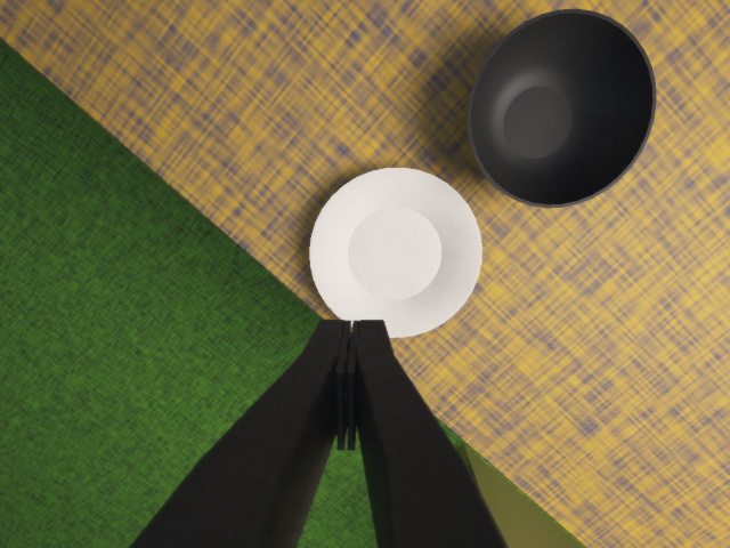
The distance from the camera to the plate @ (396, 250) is 38.5 cm.
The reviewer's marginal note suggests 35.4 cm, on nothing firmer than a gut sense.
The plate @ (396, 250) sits 38.5 cm from the camera.
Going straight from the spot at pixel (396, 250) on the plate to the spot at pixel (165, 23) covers 30.3 cm.
